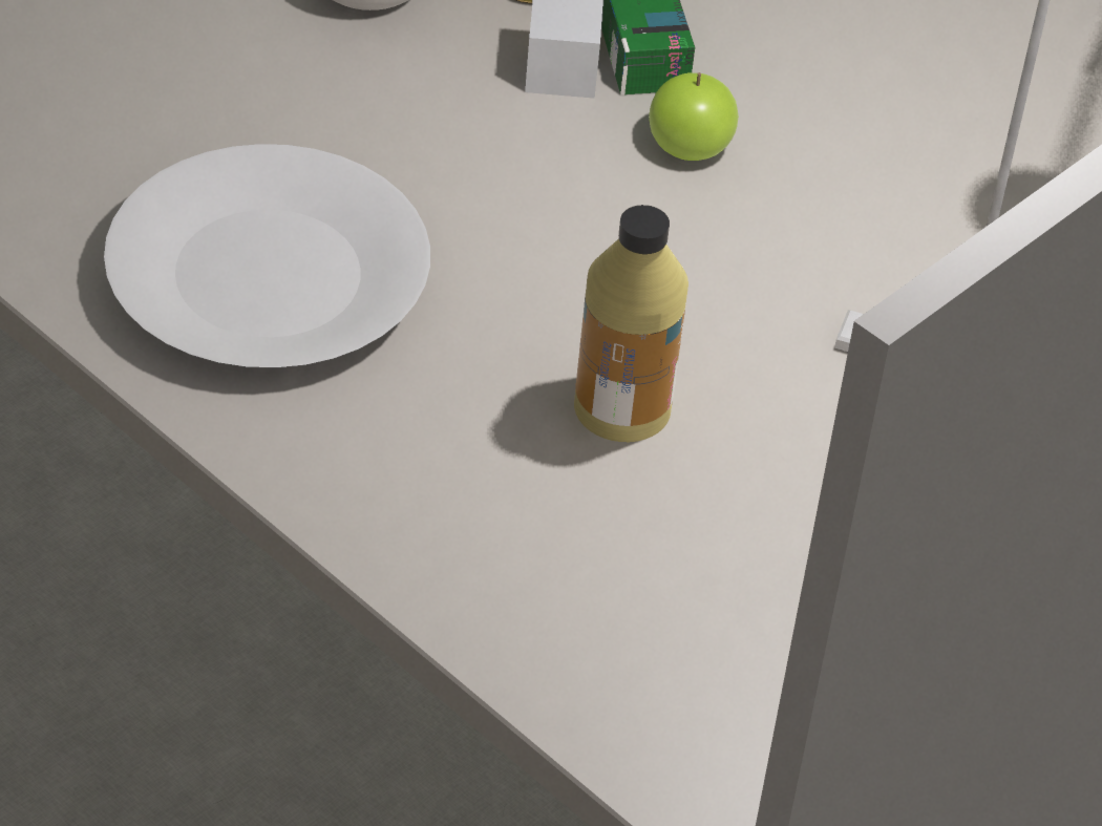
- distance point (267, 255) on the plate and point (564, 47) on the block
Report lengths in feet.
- 0.9 feet
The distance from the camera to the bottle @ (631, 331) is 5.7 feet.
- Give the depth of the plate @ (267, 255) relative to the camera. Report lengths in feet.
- 6.2 feet
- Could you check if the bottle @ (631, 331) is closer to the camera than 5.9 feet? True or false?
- true
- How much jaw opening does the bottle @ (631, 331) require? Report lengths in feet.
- 0.2 feet
